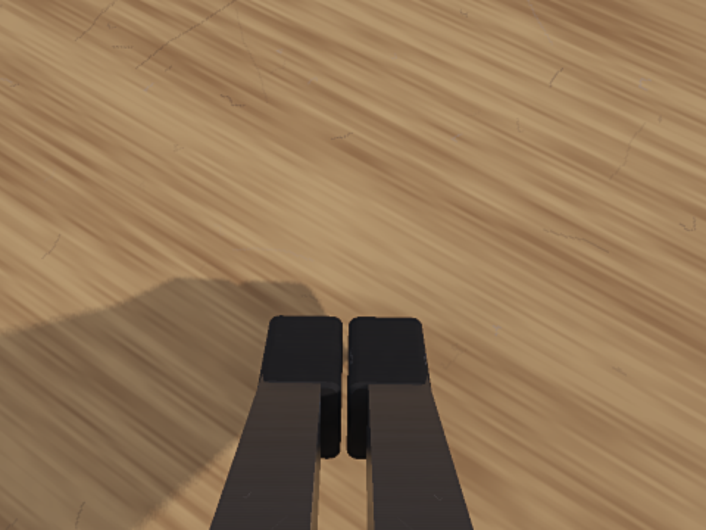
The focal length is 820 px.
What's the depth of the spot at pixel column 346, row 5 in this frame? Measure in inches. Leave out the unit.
5.6
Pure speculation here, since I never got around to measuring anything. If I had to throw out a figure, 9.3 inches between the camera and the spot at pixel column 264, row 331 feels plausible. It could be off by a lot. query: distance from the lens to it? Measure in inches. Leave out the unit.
4.7
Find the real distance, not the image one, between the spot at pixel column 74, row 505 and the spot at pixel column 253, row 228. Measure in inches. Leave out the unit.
1.9
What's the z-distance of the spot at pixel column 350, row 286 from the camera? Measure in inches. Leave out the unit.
4.8
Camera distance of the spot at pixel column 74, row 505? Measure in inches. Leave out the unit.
4.5
